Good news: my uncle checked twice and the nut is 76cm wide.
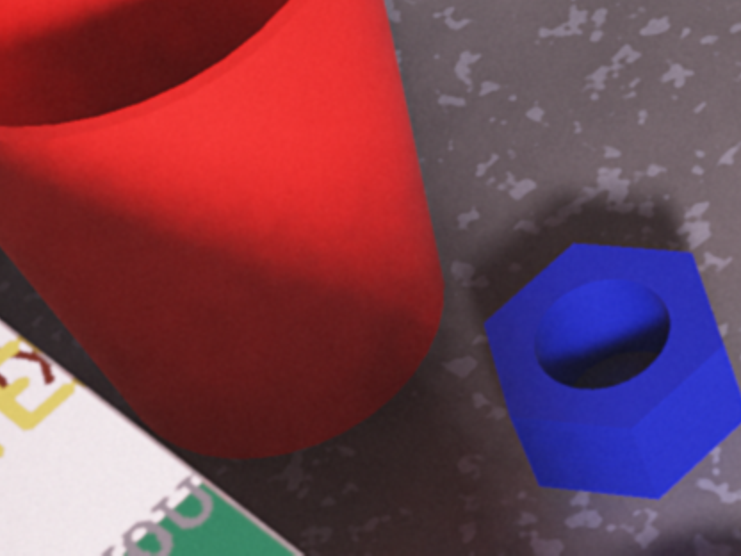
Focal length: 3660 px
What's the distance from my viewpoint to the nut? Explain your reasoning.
76cm can't be right, so I'll go by the picture.
True size ≈ 3.8 cm
Edge pixels: (508, 408), (721, 335)
Size in the image = √((721 − 508)² + (408 − 335)²) = 225 px
Depth = focal length × true size ÷ size in the image = 3660 × 3.8 ÷ 225 = 61.8 cm
